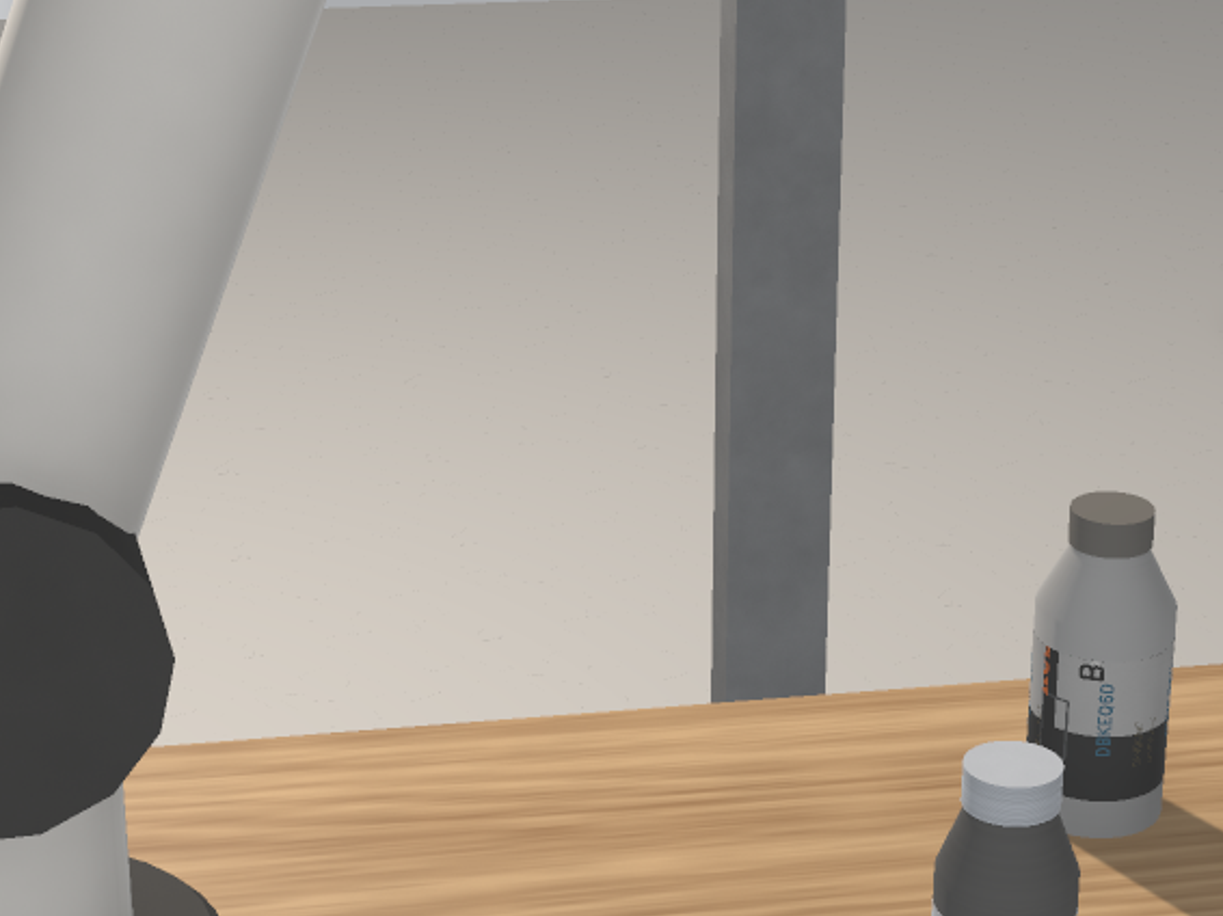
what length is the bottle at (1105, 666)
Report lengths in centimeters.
Probably 12.6 cm.
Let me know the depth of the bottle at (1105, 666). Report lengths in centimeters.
The camera is 109.5 cm from the bottle at (1105, 666).
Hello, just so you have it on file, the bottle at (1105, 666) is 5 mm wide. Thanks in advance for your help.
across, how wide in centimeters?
That 5 mm doesn't fit this picture. I'd estimate 5 cm.
